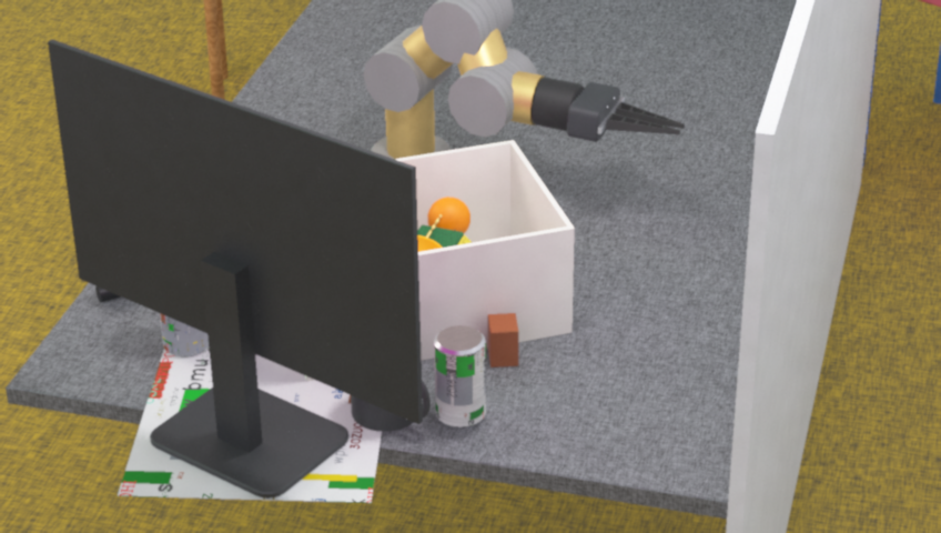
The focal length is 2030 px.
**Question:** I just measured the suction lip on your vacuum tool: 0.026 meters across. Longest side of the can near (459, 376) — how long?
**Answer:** It comes to about 0.13 meters.

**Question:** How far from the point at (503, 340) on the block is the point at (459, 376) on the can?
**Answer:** I get 0.16 meters.

